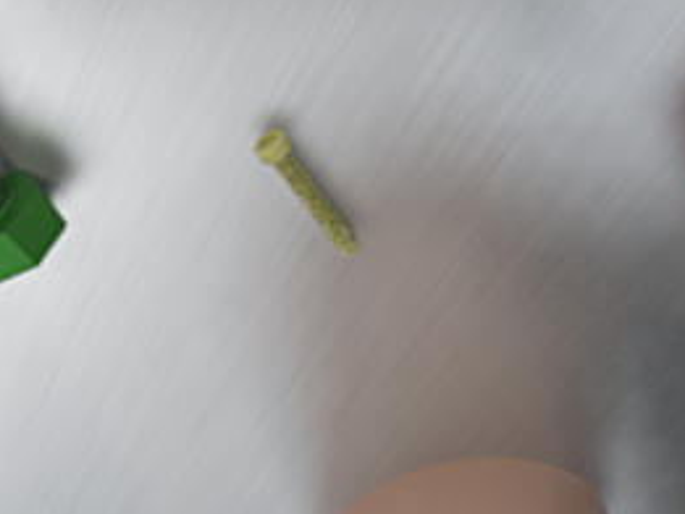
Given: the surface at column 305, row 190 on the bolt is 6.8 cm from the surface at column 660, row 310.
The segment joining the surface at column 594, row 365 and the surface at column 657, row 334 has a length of 1.3 cm.
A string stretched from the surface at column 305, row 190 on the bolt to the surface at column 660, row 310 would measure 6.8 cm.
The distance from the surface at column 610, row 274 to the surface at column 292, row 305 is 5.2 cm.
